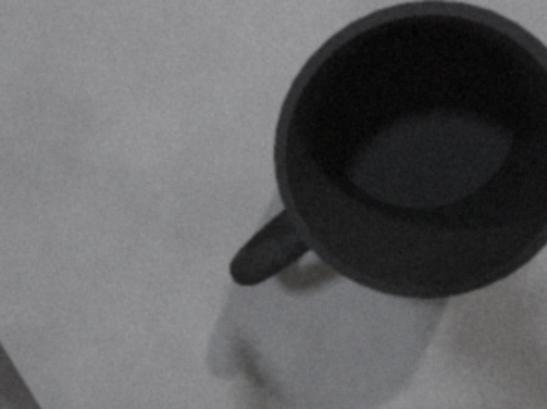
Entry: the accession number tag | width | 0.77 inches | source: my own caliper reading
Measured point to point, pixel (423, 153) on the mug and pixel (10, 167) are 6.7 inches apart.
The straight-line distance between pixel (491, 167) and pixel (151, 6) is 5.3 inches.
